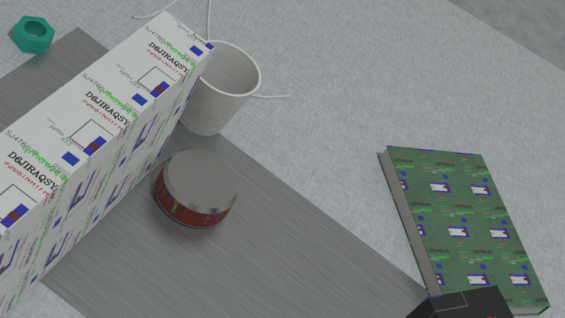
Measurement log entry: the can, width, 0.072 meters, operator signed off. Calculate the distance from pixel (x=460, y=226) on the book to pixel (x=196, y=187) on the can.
About 0.303 meters.
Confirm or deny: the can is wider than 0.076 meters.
Nope.
